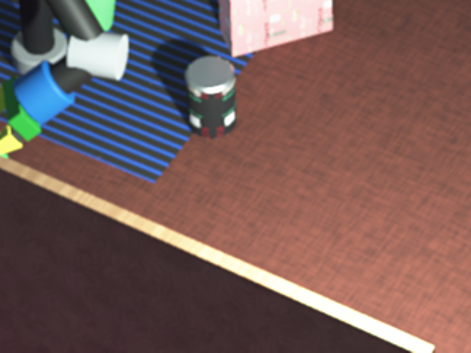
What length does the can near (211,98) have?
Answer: about 0.13 metres
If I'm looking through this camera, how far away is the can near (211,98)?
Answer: about 4.98 metres
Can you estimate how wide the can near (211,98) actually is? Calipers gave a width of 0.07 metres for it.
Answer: 0.07 metres
